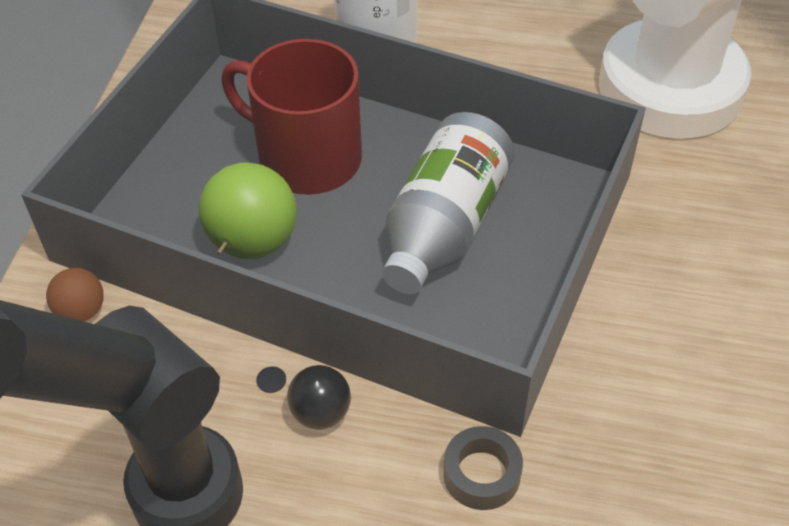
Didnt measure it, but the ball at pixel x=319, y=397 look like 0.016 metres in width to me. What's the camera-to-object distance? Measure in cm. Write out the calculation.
True size ~ 4.1 cm
Endpoints: (287, 397), (350, 397)
Size in the image = 350 - 287 = 63 px
Focal length ~ 1070 px
Depth = focal length * true size / size in the image = 1070 * 4.1 / 63 = 69.6 cm
